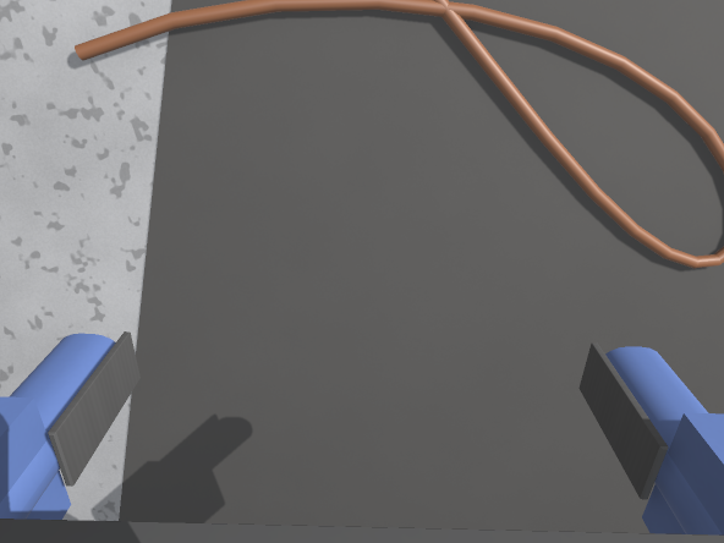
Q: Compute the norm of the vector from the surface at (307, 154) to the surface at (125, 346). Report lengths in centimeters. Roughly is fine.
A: That's roughly 10 centimeters.
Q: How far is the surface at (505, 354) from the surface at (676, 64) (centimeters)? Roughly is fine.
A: Somewhere around 12 centimeters.
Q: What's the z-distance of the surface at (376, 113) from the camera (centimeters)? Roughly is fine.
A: About 18 centimeters from the camera.
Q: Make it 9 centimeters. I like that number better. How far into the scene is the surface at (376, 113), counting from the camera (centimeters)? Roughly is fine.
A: 18 centimeters, roughly.
